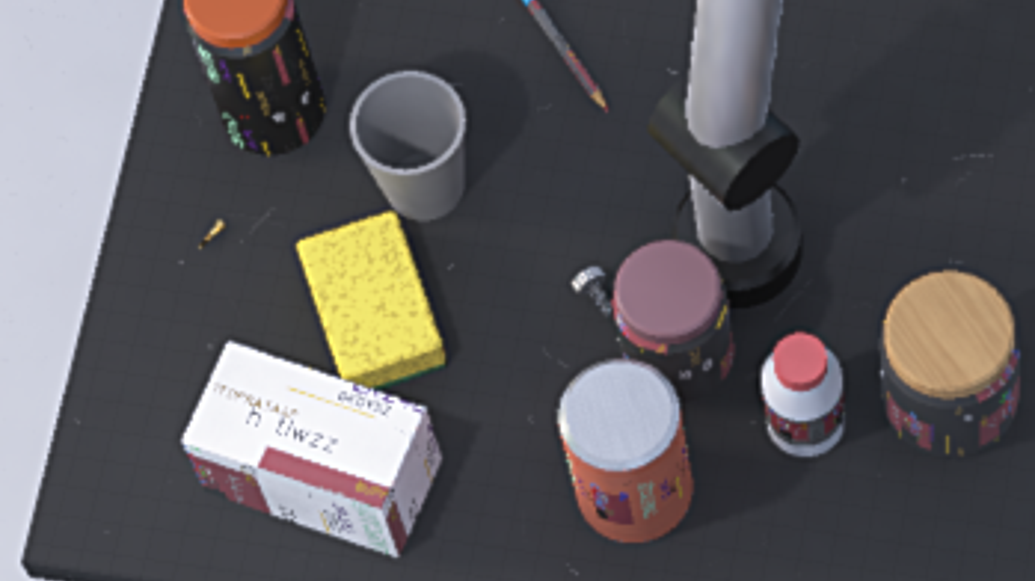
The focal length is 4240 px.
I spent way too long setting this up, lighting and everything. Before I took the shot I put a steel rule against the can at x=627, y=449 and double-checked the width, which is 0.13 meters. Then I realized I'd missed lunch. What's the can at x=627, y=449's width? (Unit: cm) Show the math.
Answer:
True size = 13.0 cm, as given
So the width is 13.0 cm.
